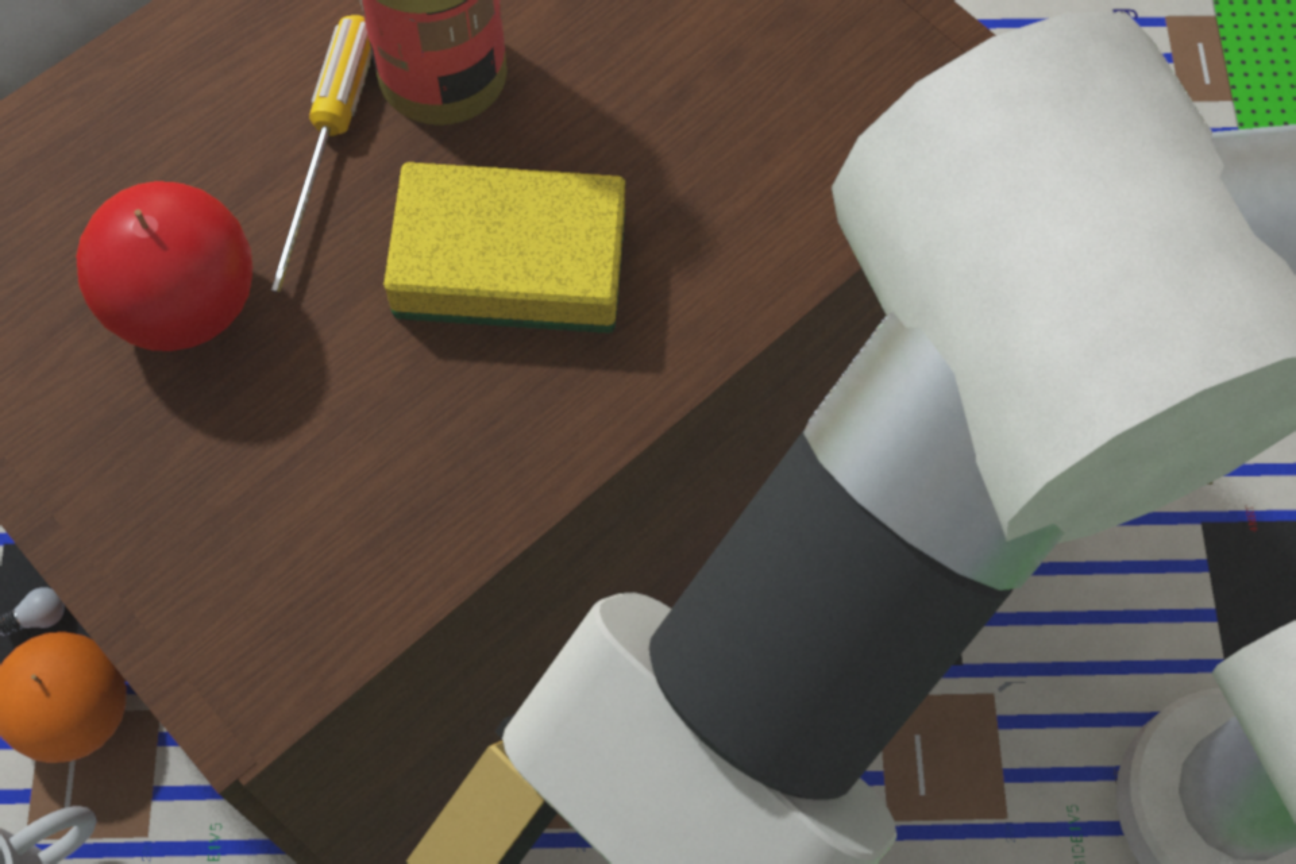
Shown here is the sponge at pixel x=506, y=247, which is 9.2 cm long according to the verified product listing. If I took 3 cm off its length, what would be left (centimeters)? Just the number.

6.2

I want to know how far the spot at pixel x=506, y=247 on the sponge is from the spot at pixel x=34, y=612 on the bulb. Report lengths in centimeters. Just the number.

43.7

